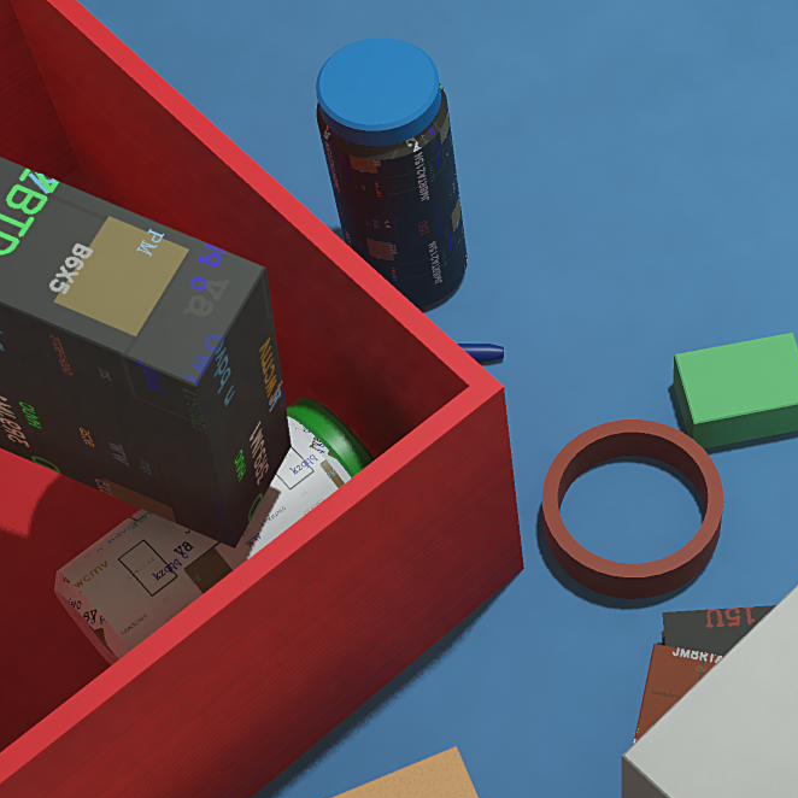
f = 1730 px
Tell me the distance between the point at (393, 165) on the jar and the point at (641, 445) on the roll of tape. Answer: 19 cm
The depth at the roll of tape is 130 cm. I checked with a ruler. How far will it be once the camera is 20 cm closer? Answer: 110 cm
